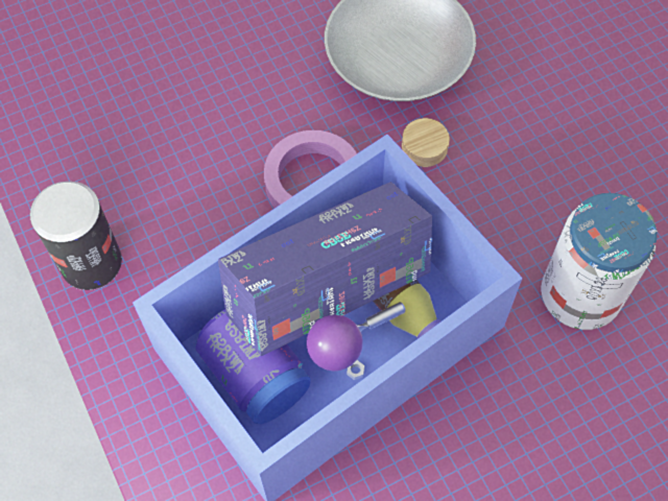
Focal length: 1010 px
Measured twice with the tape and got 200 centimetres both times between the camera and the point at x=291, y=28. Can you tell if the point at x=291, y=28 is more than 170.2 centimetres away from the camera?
yes

